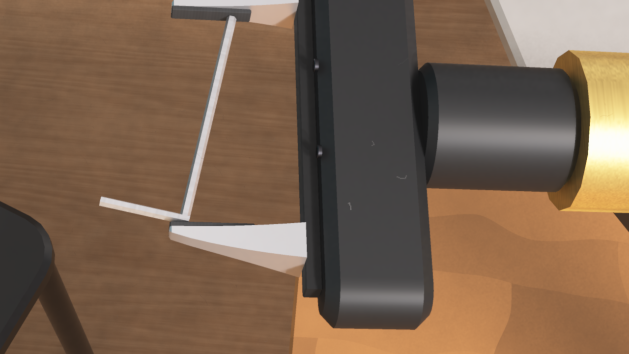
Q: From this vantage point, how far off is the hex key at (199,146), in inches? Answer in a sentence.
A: In camera coordinates, the hex key at (199,146) has a depth of 20 inches.
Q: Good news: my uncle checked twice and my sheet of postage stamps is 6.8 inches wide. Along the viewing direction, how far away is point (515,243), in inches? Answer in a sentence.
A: The z-distance from the camera to point (515,243) is 34.6 inches.
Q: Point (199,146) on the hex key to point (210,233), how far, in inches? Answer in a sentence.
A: A straight line from point (199,146) on the hex key to point (210,233) would be 1.3 inches long.
